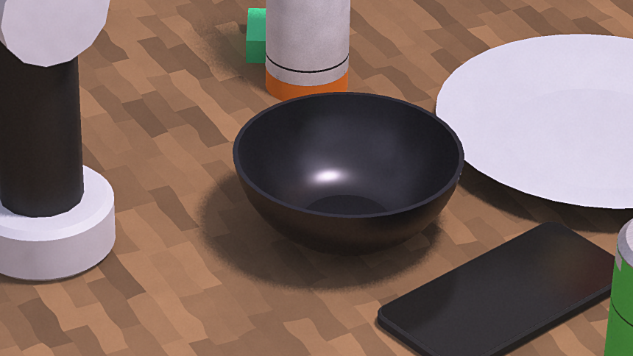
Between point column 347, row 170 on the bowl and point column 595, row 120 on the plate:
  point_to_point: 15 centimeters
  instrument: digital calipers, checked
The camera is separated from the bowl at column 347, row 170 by 114 centimeters.
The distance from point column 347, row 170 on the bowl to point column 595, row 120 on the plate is 15 centimeters.
